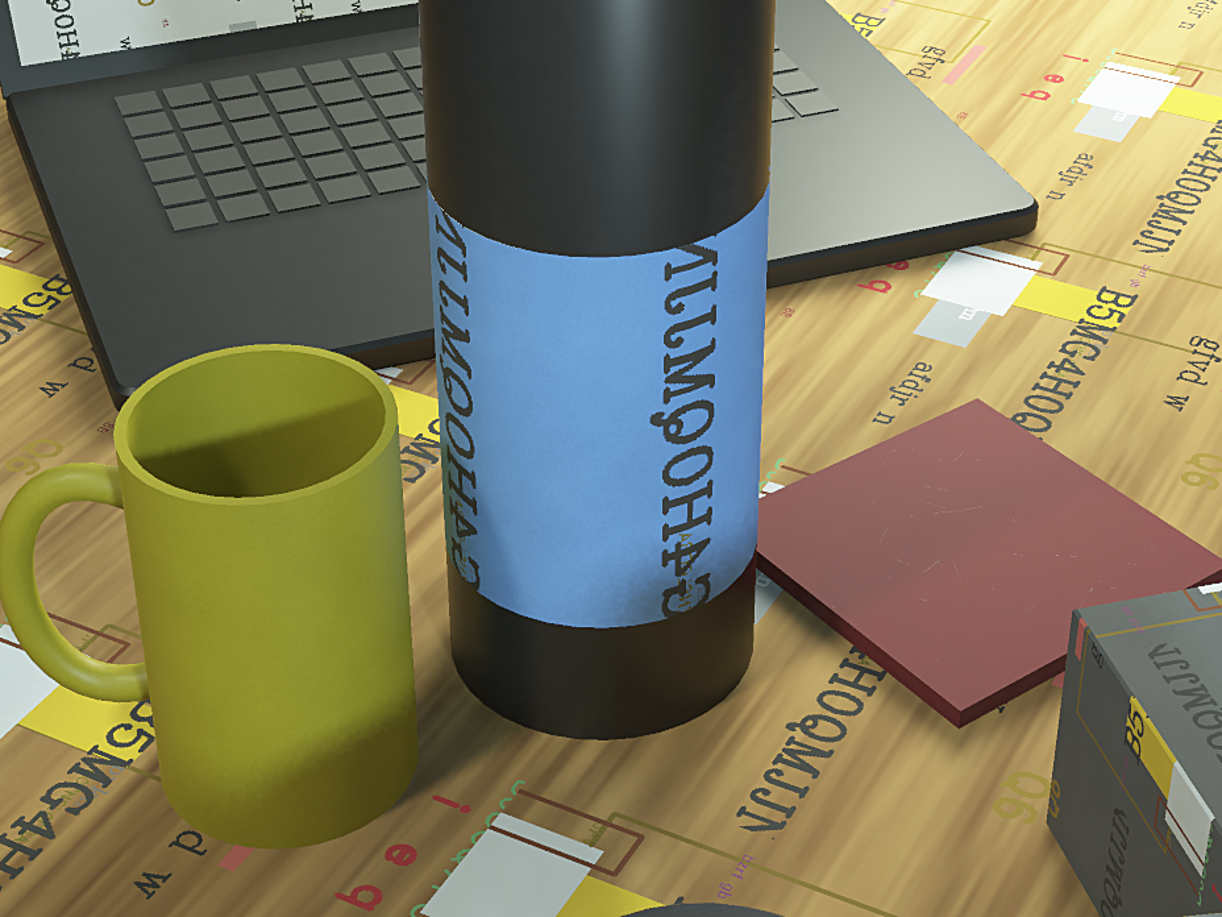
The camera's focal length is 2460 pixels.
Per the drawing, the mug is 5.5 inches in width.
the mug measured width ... 5.5 inches
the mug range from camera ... 30.9 inches
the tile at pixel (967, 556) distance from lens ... 38.2 inches
